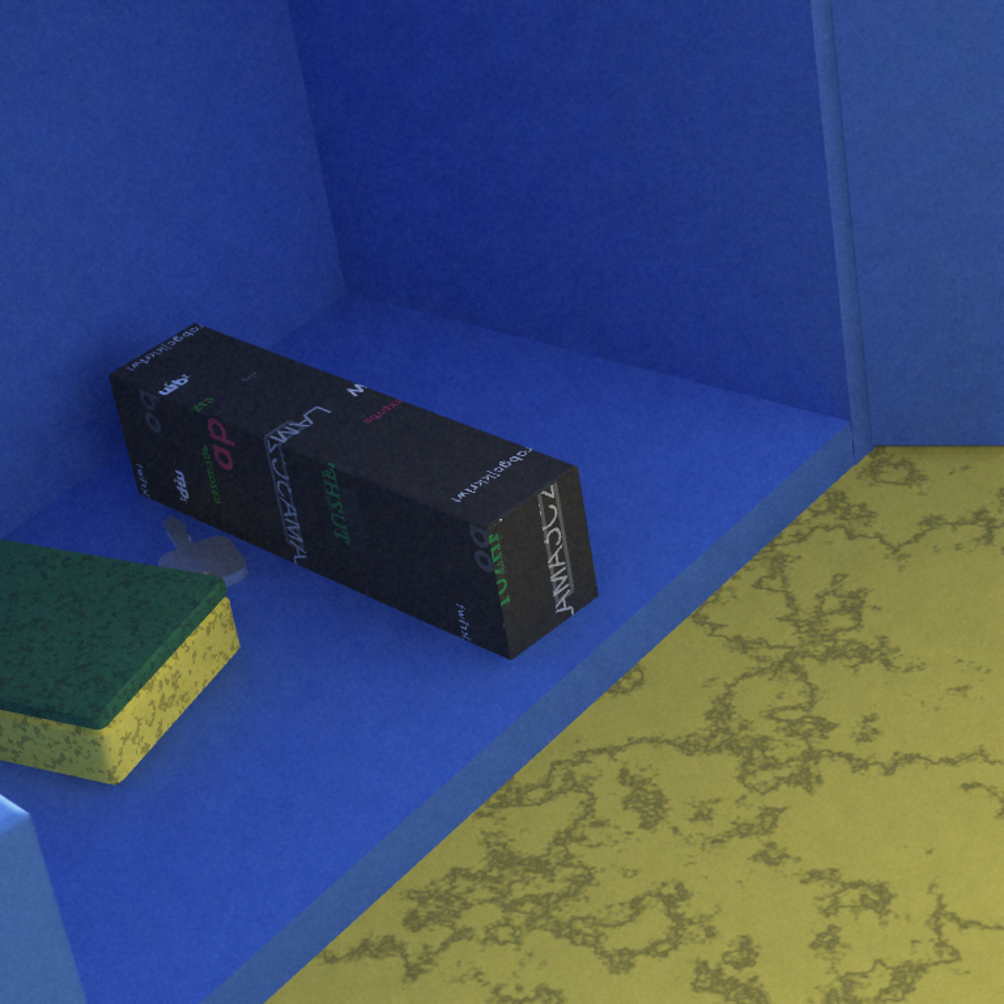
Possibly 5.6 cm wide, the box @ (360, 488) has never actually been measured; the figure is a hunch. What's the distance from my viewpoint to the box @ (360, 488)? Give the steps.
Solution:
True size ~ 6.1 cm
Edges: (315, 571), (392, 397)
Size in pixels = sqrt((392 - 315)**2 + (571 - 397)**2) = 190 px
Focal length ~ 2850 px
Distance = focal length * true size / size in pixels = 2850 * 6.1 / 190 = 91.5 cm
